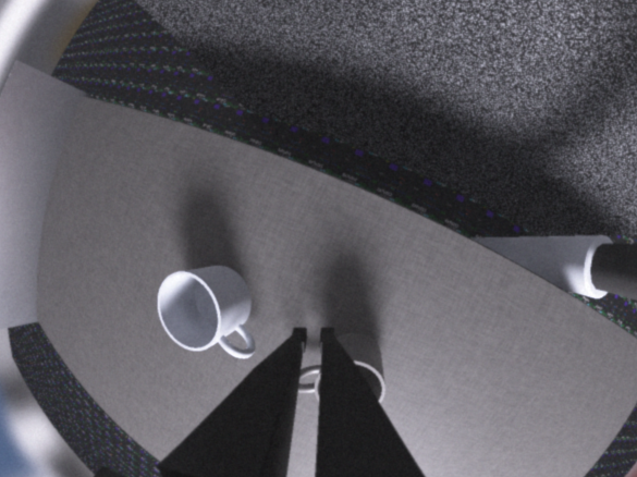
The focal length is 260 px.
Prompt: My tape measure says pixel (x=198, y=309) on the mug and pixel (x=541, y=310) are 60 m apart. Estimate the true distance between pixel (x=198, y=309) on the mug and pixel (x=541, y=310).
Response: Roughly 0.469 m. The 60 m figure must have the wrong number or unit.

